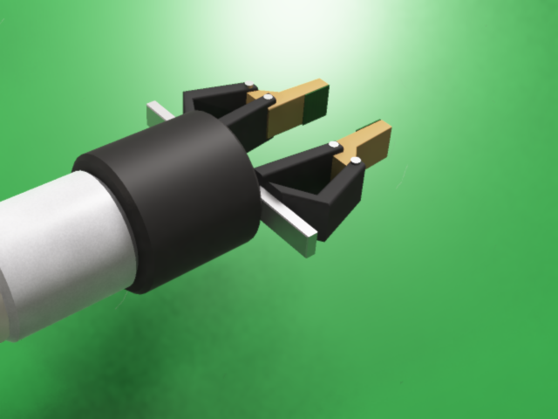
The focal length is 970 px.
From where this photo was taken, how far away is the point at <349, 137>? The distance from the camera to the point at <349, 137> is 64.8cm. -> 64.8cm
